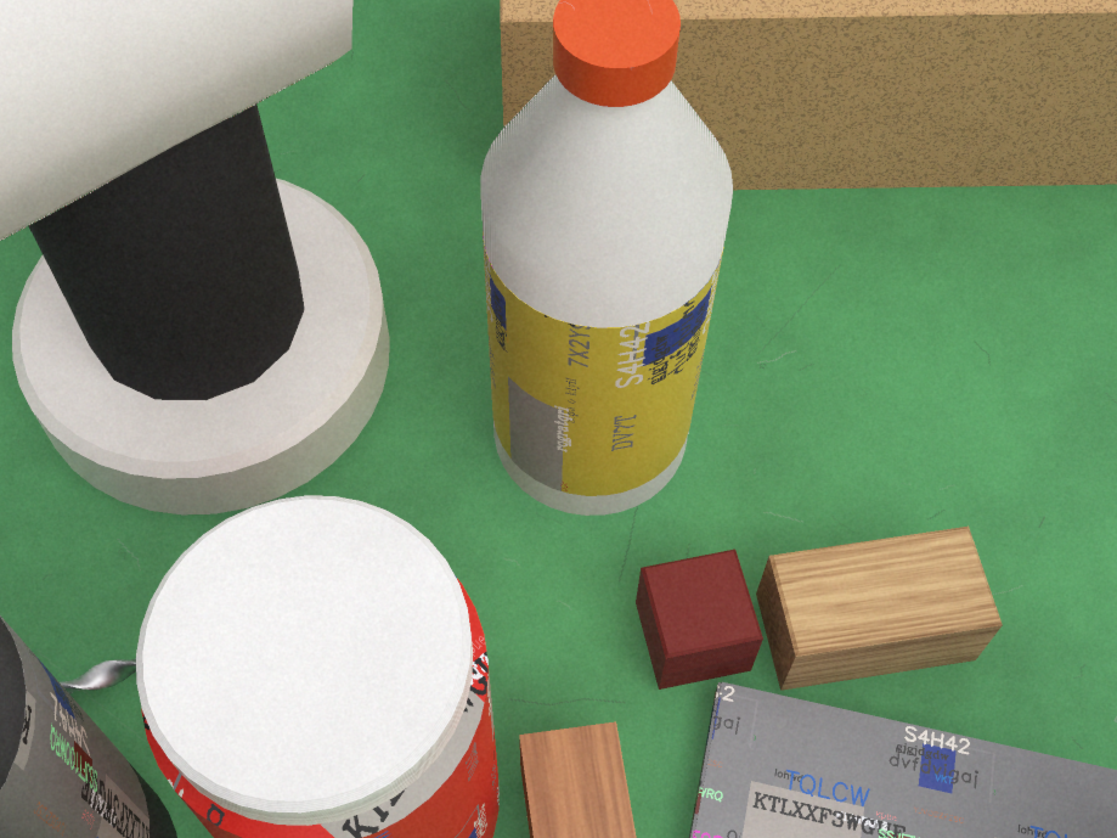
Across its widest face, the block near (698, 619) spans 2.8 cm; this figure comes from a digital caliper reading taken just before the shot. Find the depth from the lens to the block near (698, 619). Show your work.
True span = 2.8 cm (from the question)
Opposite edges: (643, 629), (753, 607)
Apparent span = √((753 - 643)² + (629 - 607)²) = 112 px
Focal length ≈ 1420 px
Distance from the camera = focal length · true span / apparent span = 1420 · 2.8 / 112 = 35.5 cm
